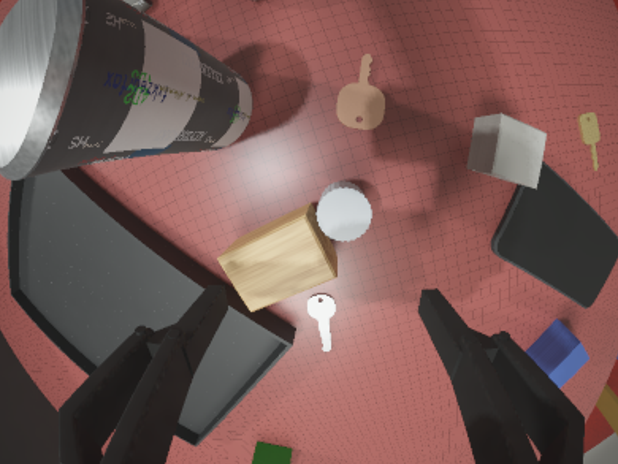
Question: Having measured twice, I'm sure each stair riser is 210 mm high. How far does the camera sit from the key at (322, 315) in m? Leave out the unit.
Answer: 0.189

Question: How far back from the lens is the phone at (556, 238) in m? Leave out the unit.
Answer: 0.15

